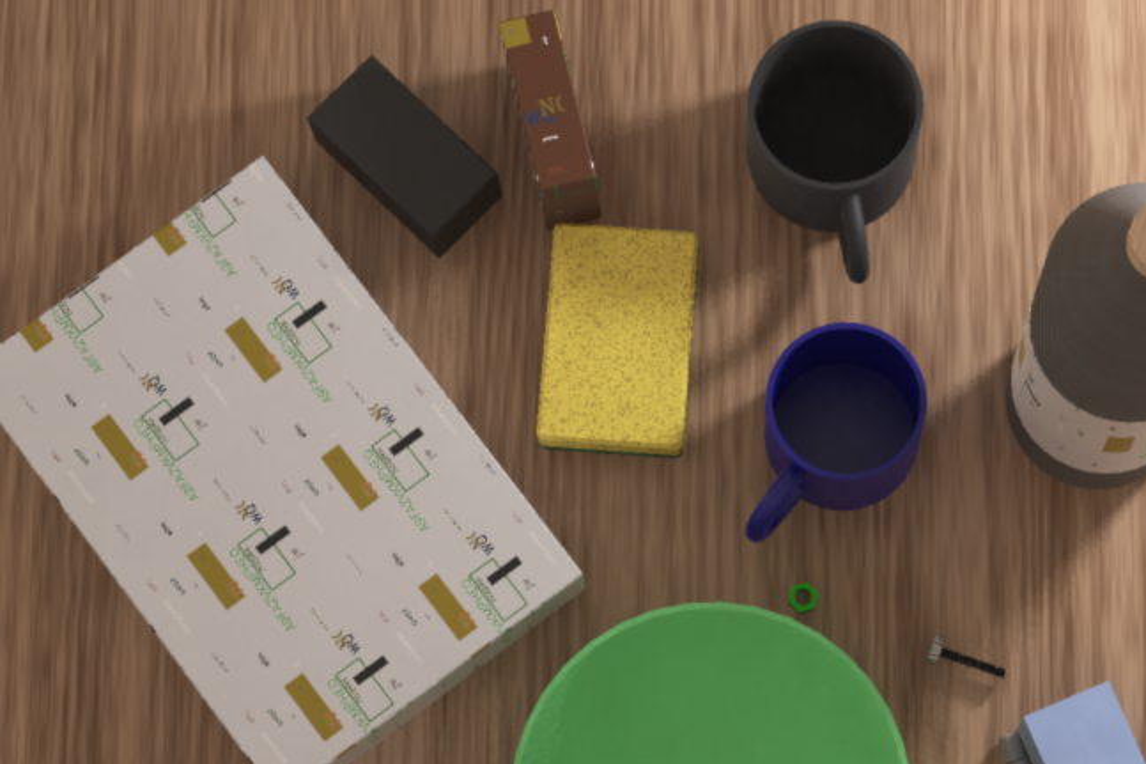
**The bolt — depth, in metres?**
1.82

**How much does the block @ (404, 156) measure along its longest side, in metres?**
0.09

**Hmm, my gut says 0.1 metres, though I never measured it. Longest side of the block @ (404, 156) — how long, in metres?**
0.09

